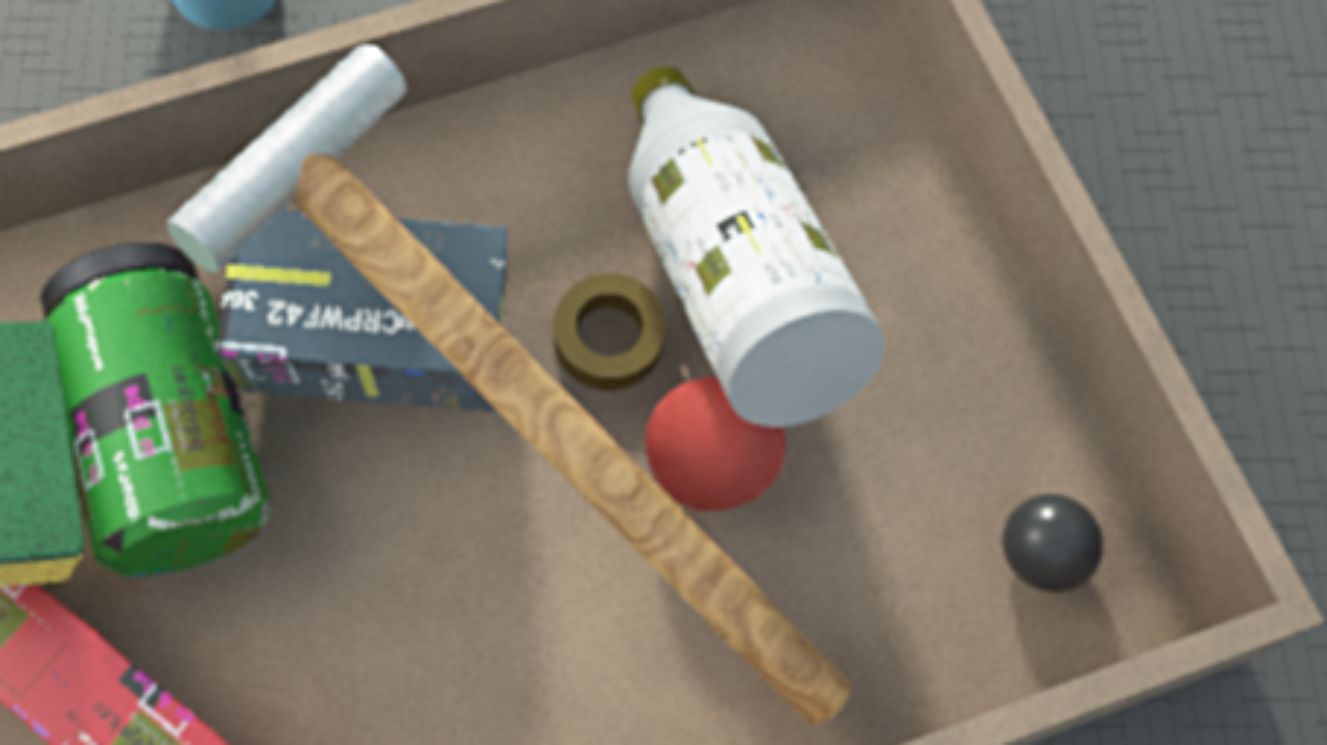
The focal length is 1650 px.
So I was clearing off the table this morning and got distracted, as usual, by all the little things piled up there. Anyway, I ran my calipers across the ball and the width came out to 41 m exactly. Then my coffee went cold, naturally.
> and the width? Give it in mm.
That 41 m doesn't fit this picture. I'd estimate 41 mm.
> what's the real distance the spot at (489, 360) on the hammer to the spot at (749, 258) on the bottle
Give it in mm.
118 mm
